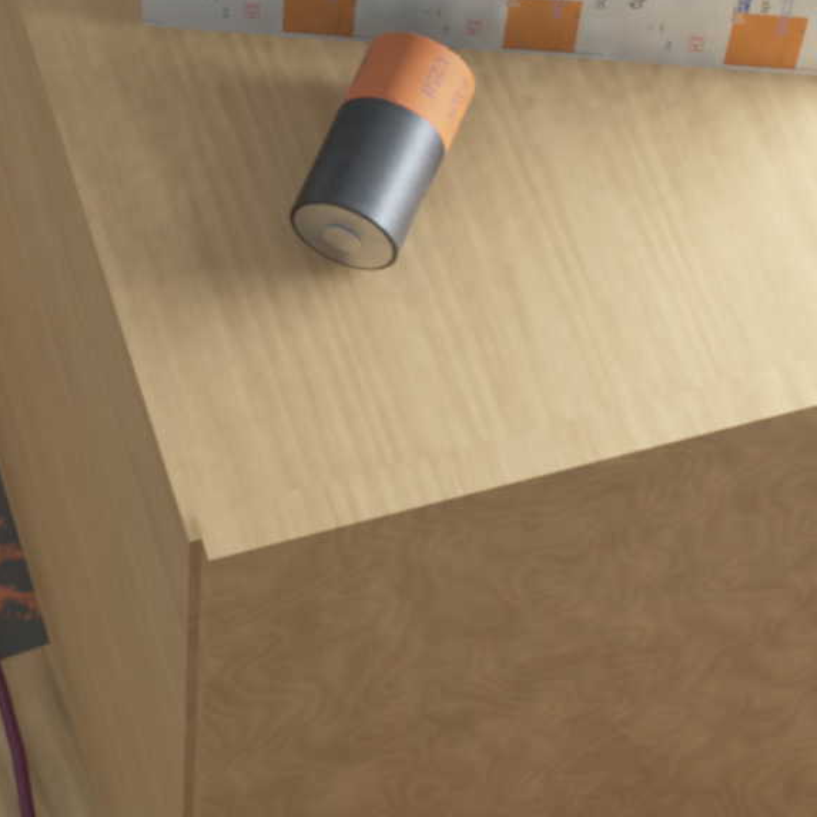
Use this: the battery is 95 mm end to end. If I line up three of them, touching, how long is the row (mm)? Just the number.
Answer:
285
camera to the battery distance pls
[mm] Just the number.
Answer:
1519
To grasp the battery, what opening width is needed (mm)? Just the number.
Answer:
45
